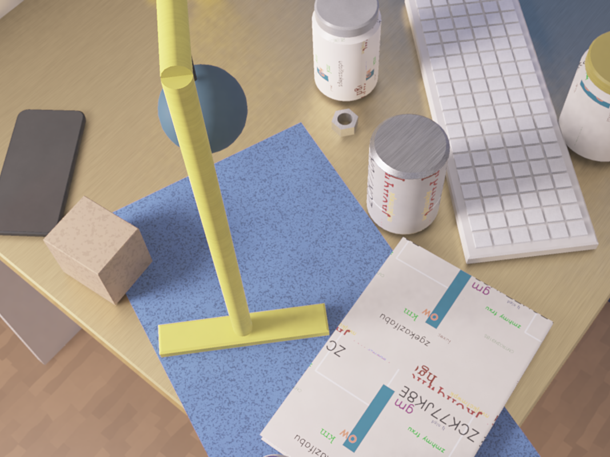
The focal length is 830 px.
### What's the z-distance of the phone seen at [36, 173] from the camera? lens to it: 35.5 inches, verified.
35.5 inches

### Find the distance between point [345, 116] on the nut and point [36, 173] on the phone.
13.5 inches

